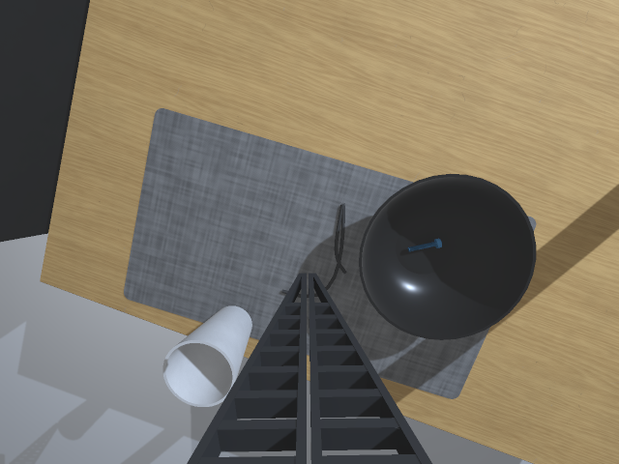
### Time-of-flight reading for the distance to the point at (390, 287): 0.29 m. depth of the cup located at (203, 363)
0.287 m.

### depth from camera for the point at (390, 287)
0.29 m.

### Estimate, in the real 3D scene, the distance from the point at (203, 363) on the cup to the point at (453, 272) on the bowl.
0.276 m.

